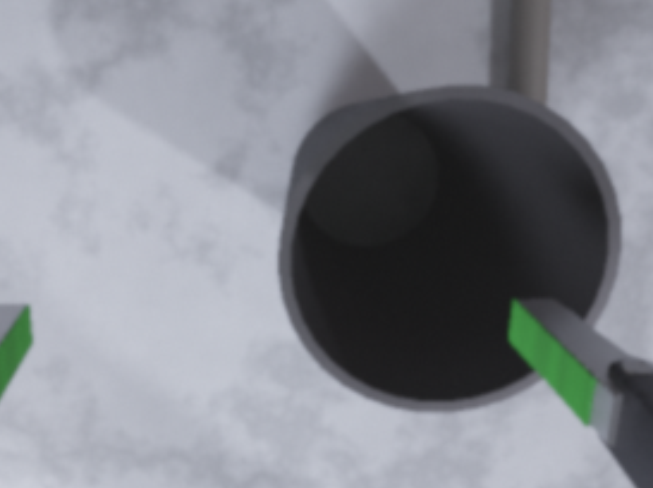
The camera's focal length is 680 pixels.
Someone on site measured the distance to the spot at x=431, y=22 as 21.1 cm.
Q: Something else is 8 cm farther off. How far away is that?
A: 29.1 cm
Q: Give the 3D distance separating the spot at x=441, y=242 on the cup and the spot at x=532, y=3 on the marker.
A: about 7.4 cm
